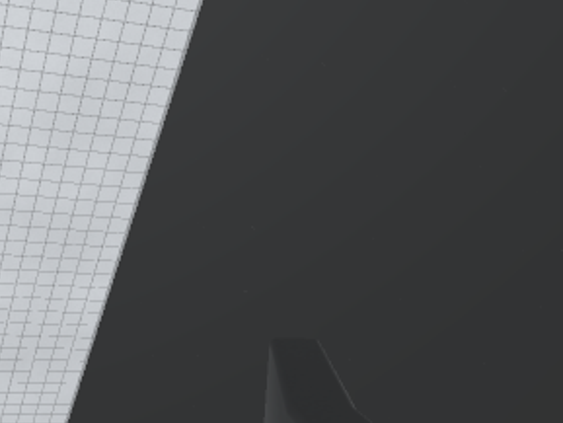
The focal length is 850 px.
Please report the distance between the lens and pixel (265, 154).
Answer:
159 centimeters
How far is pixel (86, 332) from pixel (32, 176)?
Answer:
9.9 centimeters
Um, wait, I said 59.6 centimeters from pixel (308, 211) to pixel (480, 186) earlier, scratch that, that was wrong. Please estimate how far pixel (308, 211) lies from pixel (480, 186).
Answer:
36.7 centimeters
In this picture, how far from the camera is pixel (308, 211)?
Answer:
172.2 centimeters
